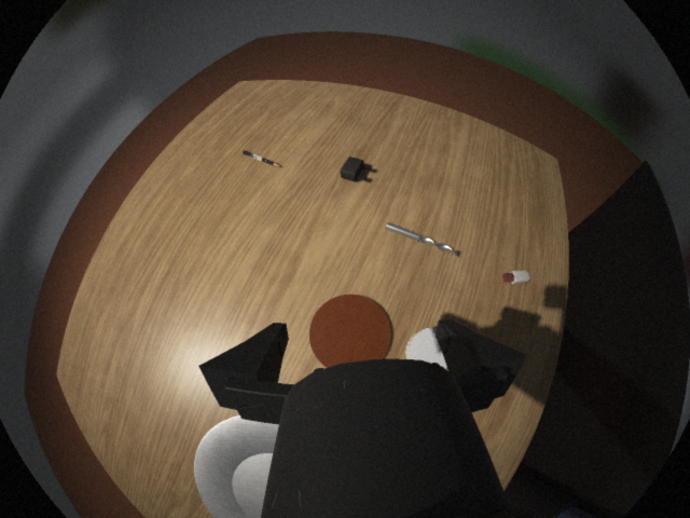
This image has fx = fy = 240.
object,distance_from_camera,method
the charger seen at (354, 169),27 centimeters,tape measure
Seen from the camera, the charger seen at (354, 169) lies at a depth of 27 centimeters.
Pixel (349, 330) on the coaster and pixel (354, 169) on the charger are 18 centimeters apart.
